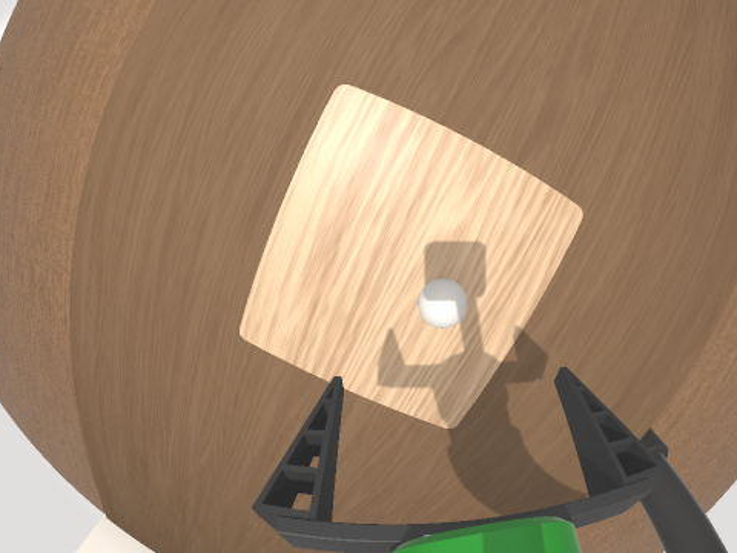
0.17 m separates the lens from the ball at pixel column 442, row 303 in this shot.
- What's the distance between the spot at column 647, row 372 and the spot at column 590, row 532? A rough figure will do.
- around 1.87 m
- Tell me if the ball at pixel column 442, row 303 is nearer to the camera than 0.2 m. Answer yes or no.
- yes
